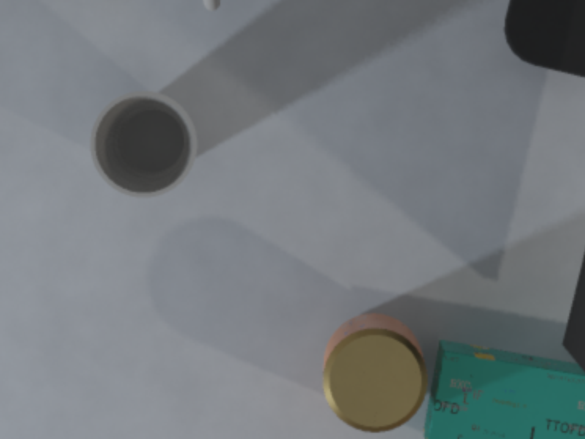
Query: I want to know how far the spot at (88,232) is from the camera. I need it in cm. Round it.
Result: 200
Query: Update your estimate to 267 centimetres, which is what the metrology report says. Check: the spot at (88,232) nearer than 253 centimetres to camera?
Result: No.
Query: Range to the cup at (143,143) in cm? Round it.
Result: 266
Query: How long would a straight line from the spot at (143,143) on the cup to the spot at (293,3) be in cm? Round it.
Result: 18
